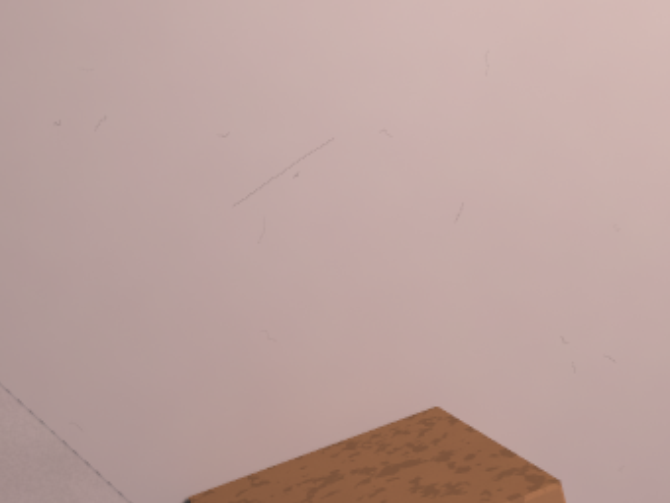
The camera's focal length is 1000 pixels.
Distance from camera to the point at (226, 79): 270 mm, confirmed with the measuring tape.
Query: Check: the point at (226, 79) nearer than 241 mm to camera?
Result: No.
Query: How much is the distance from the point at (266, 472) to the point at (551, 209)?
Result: About 114 mm.
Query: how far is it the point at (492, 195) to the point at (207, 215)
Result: About 84 mm.
